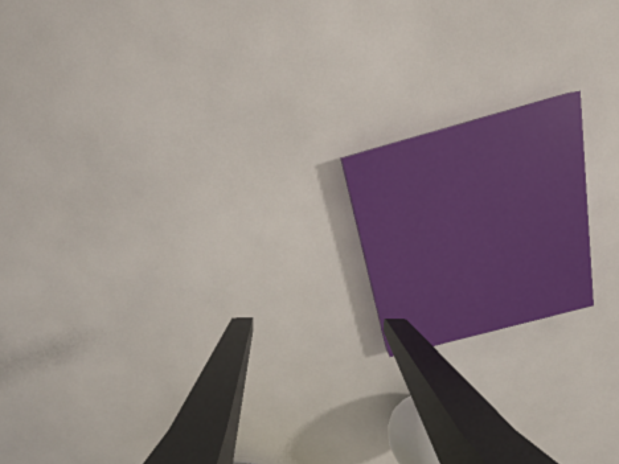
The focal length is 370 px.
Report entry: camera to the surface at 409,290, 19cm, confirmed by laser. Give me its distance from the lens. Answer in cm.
19cm
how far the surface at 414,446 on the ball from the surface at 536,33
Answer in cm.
19.8cm
